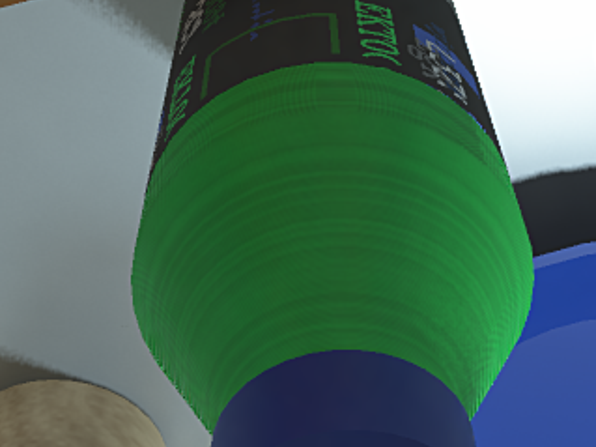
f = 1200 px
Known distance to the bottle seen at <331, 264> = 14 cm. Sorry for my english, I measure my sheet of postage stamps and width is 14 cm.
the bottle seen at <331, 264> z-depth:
14 cm.
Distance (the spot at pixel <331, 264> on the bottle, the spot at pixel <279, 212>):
1 cm.
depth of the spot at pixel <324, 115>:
15 cm.
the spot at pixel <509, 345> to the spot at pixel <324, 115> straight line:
4 cm.
